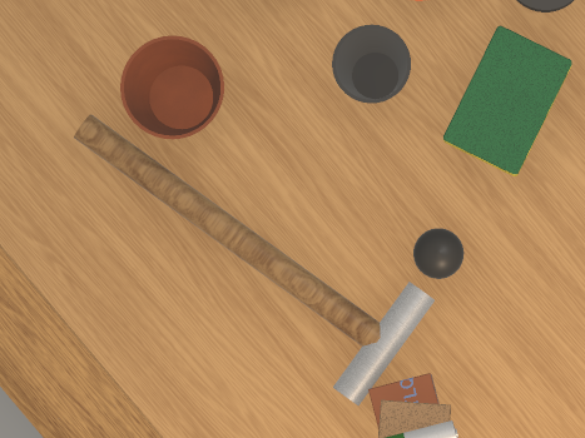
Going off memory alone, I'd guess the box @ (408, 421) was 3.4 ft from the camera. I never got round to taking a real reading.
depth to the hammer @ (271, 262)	10.9 ft
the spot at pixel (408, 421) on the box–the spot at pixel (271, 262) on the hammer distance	0.7 ft
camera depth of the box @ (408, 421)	10.4 ft
